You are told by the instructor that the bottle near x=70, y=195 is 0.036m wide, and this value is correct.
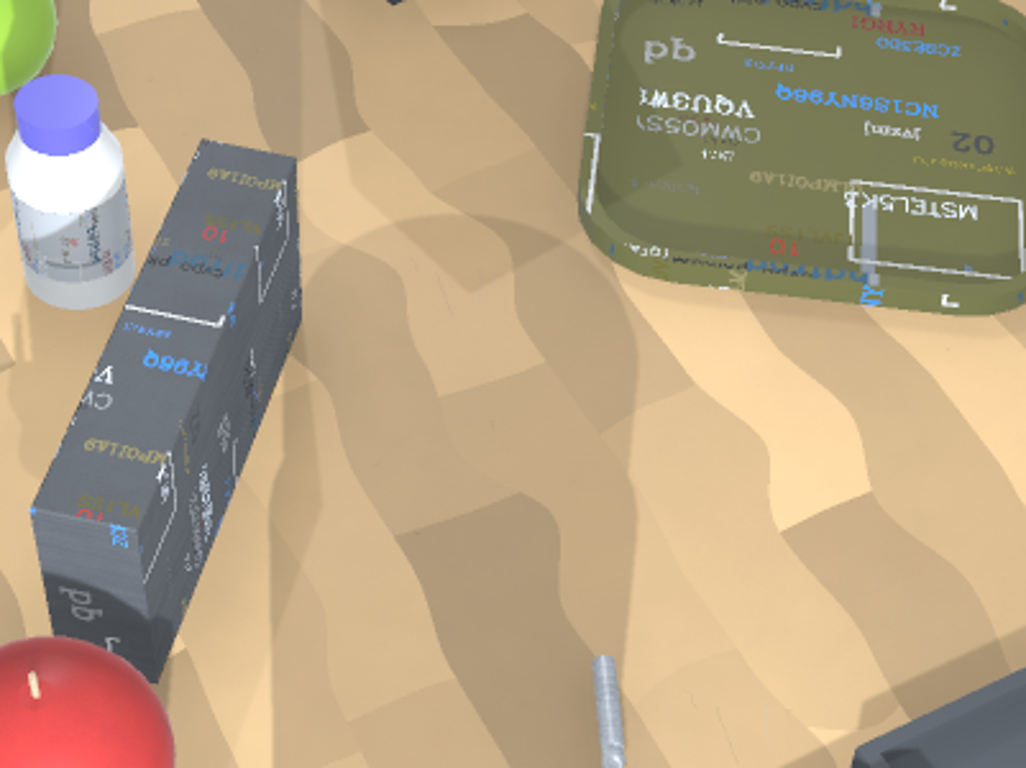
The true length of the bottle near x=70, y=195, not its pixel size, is 0.079m.
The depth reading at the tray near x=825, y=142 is 0.862m.
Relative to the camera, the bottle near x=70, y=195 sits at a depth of 0.743m.
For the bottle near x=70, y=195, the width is 0.036m.
